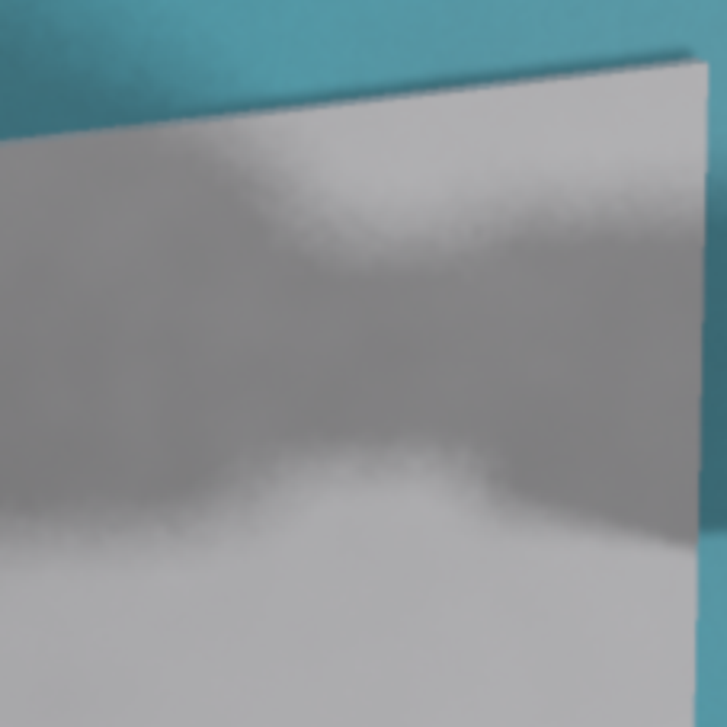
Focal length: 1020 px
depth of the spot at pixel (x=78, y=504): approximately 9.5 centimetres
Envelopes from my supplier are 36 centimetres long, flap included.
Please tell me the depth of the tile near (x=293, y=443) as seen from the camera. approximately 9.4 centimetres
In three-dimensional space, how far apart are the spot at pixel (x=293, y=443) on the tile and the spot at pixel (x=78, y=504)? approximately 2.1 centimetres
